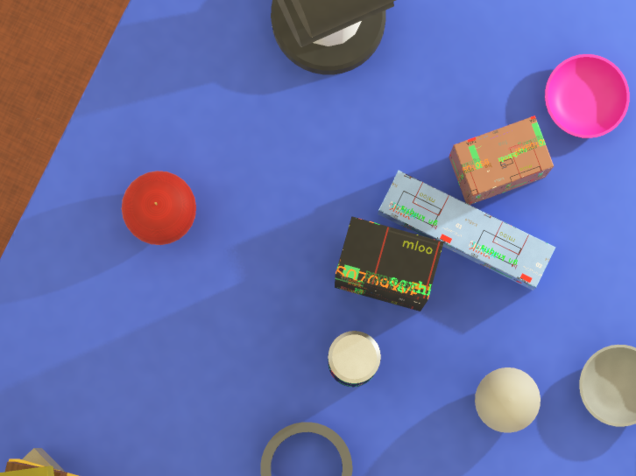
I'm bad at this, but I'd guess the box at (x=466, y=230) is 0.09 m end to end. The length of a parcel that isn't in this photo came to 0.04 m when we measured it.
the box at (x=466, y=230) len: 0.19 m
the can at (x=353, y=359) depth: 2.23 m
